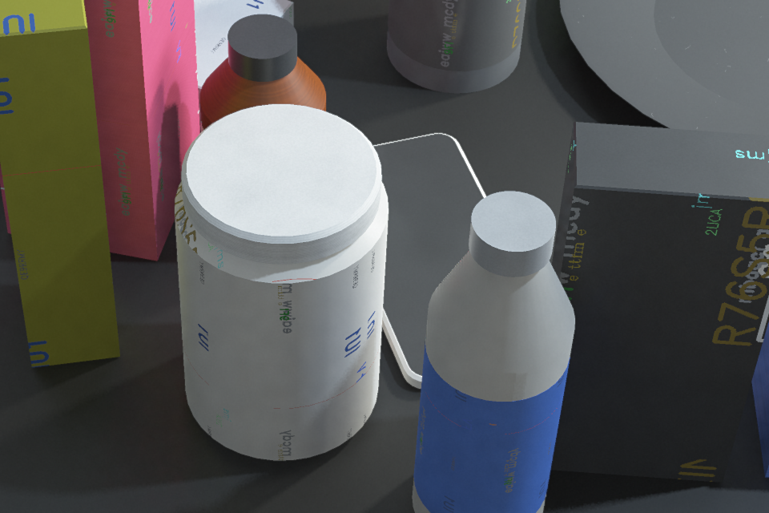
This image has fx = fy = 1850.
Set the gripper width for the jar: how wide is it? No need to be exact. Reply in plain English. It measures about 8 centimetres.
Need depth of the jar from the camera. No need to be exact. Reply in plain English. That's 70 centimetres.
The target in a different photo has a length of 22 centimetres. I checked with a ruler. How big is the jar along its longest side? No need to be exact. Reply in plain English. Looks like 15 centimetres.
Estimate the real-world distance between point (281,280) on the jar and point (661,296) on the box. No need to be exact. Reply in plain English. Estimated: 14 centimetres.
